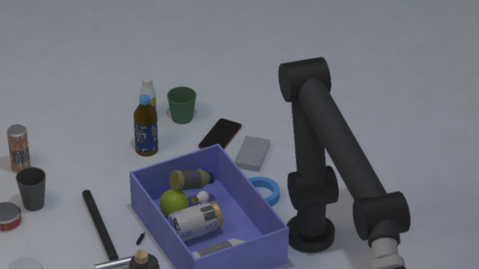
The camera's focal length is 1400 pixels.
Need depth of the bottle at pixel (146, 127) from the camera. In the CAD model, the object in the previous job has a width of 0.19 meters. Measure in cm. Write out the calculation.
Real size ~ 6.0 cm
Edges: (134, 125), (157, 125)
Size in pixels = 157 - 134 = 23 px
Depth = focal length * real size / size in pixels = 1400 * 6.0 / 23 = 365.2 cm
